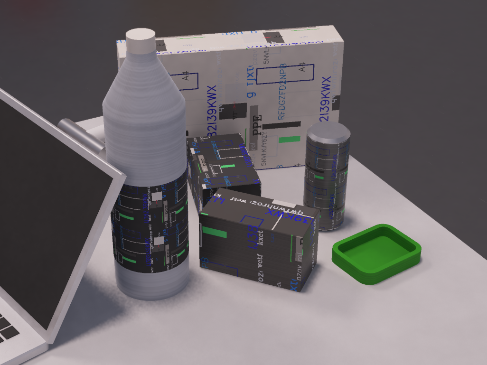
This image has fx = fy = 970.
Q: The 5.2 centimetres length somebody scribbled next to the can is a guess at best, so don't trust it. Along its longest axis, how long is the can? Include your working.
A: Depth ~ 120.5 cm
Edge pixels: (321, 230), (329, 121)
Span in the image = sqrt((329 - 321)**2 + (230 - 121)**2) = 109 px
Actual span = depth * span in the image / focal length = 120.5 * 109 / 970 = 13.5 cm
